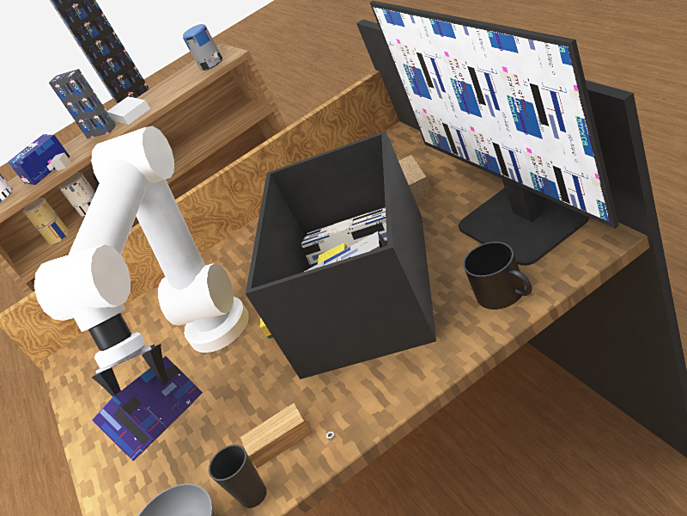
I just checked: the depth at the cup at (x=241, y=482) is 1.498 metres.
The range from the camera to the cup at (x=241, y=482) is 1.498 metres.
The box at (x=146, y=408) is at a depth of 1.6 metres.
